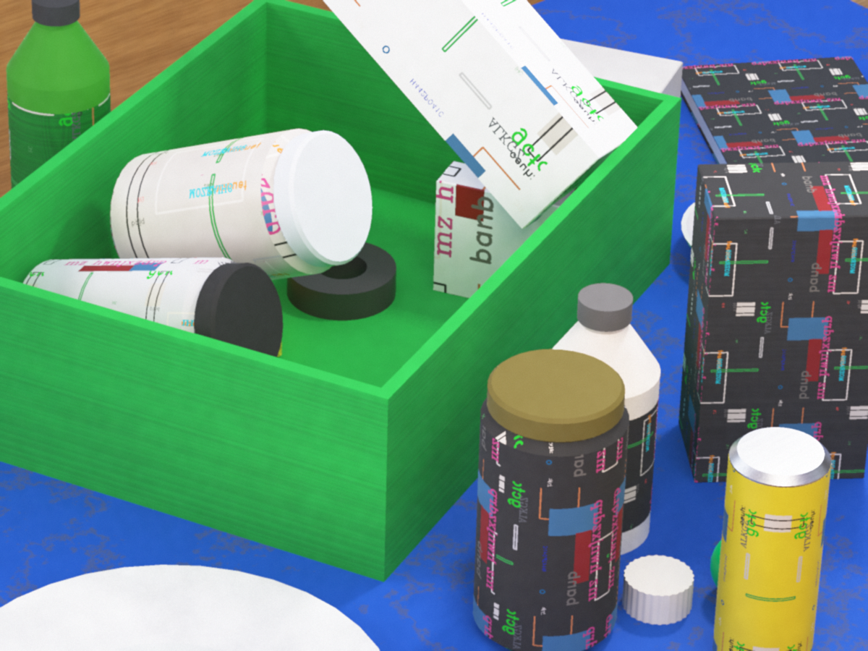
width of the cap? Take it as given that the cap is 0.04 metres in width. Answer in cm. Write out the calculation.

True span = 4.0 cm (given)
No estimate is needed, so the answer is 4.0 cm.
